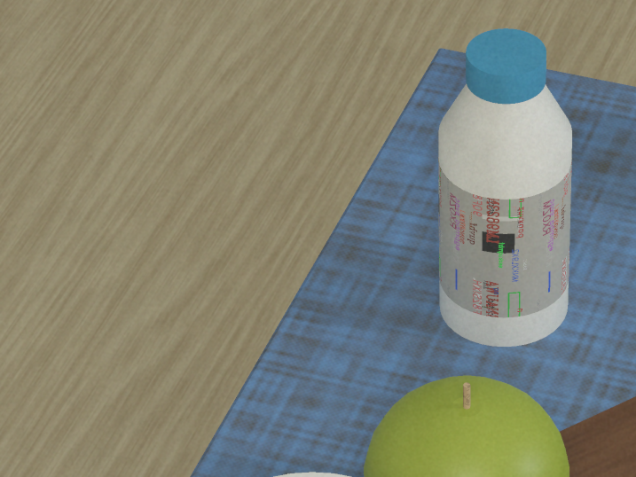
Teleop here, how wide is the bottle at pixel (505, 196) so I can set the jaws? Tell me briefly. It's about 0.05m across.
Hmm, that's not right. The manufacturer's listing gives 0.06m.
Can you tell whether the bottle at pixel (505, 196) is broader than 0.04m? Yes
